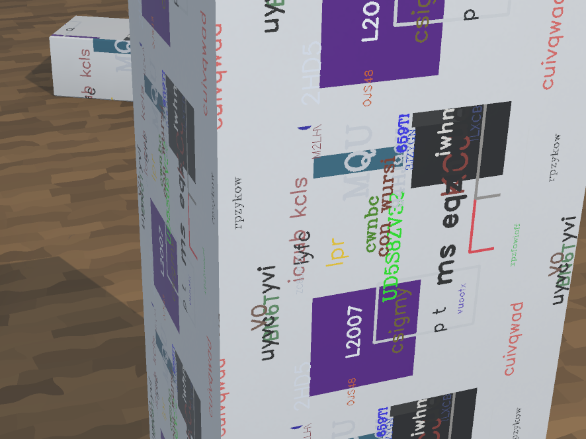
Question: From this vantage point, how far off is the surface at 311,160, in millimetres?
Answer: 181

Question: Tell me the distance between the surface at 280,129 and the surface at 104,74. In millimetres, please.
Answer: 452

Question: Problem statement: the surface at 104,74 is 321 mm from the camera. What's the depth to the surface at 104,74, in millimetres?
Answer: 321

